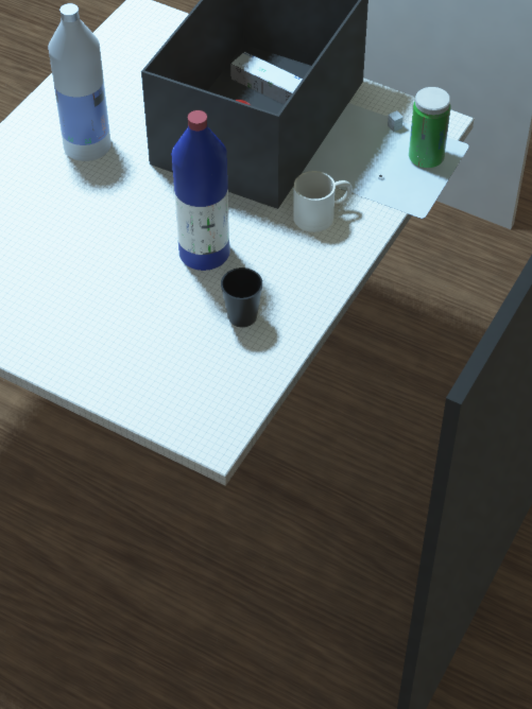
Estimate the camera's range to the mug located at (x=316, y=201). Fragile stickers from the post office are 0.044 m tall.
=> roughly 2.4 m
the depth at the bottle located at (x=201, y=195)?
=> roughly 2.26 m
